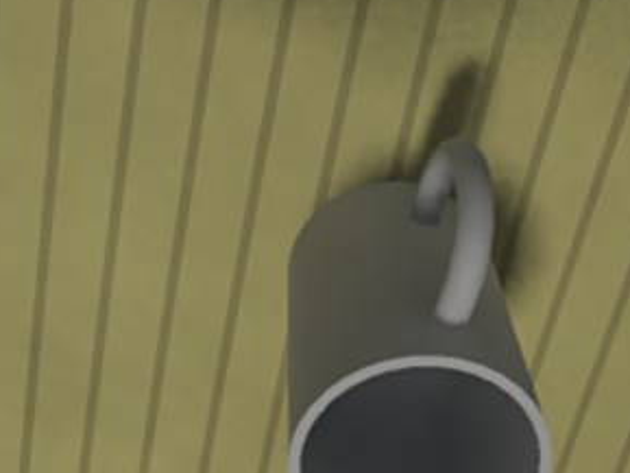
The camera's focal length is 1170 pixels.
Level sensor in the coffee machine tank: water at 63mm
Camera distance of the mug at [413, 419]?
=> 381mm.
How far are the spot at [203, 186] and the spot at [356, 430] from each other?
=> 95mm.
